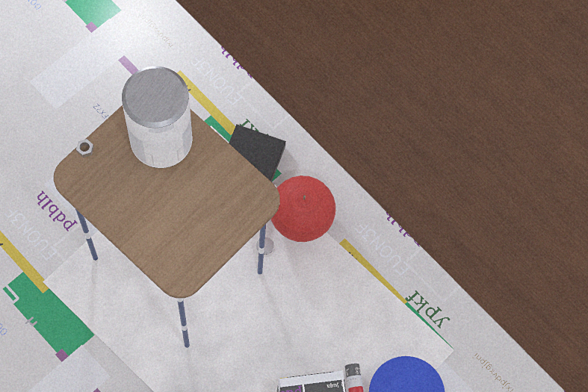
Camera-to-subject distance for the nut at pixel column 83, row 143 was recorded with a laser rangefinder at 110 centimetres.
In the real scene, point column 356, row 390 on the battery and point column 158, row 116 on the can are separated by 39 centimetres, point to point.
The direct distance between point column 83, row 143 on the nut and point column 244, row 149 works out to 27 centimetres.
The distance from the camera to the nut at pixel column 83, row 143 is 110 centimetres.
